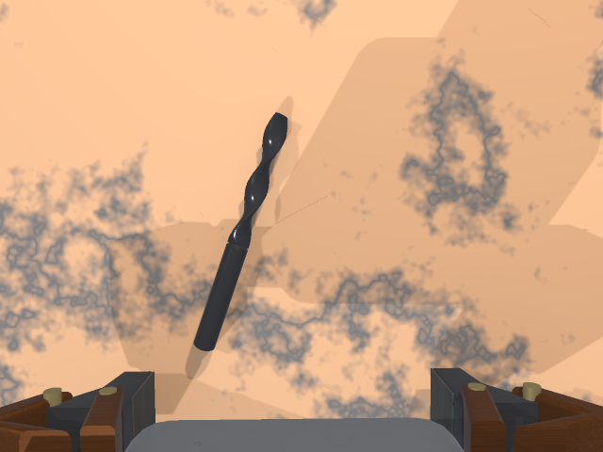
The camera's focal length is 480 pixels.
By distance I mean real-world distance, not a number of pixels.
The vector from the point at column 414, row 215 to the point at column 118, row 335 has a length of 11 centimeters.
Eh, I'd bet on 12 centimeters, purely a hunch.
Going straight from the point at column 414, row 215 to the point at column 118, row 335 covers 11 centimeters.
